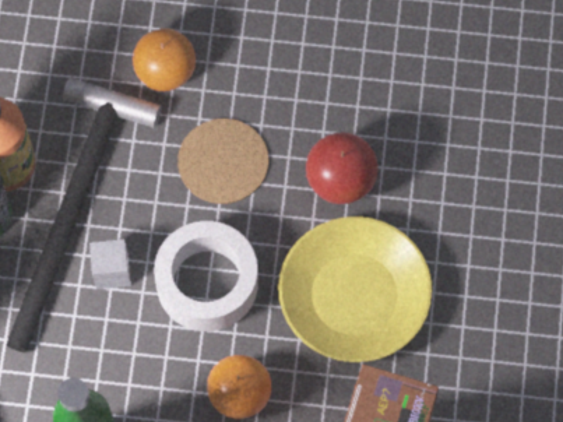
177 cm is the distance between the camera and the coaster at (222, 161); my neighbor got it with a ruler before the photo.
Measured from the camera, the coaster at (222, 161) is 177 cm away.
